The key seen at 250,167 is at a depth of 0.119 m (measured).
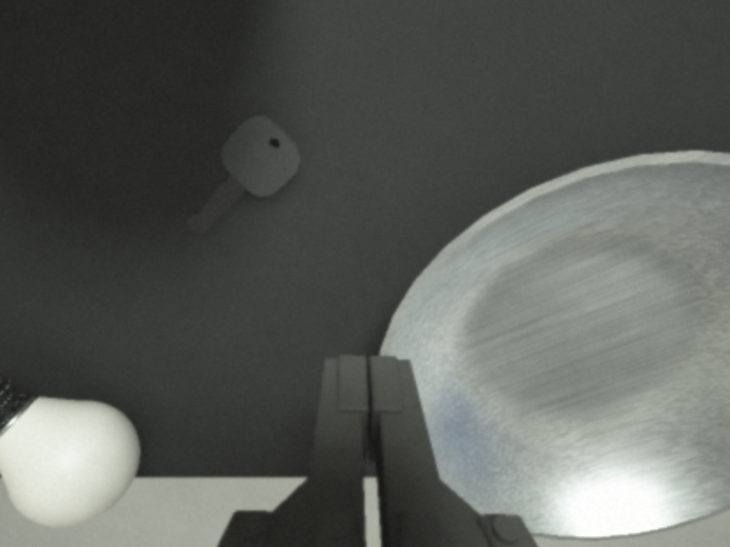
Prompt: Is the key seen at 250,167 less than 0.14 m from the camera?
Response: Yes

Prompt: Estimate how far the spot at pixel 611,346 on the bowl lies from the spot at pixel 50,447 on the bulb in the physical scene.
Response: 0.173 m

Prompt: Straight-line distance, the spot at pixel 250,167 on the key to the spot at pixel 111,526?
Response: Straight line: 1.173 m.

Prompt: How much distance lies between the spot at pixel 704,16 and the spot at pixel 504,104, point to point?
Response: It comes to 0.045 m.

